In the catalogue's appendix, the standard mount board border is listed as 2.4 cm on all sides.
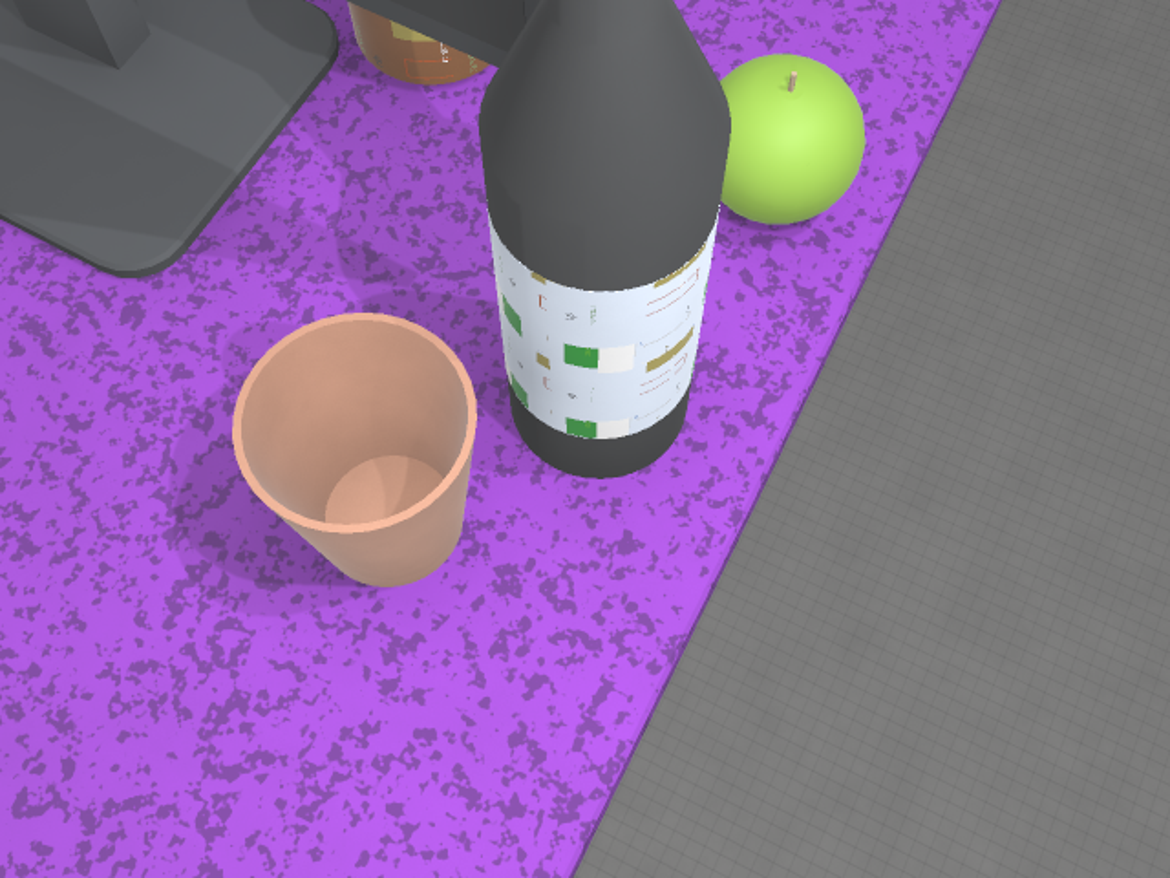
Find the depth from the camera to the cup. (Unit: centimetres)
54.1 cm
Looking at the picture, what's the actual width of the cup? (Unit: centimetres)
9.2 cm
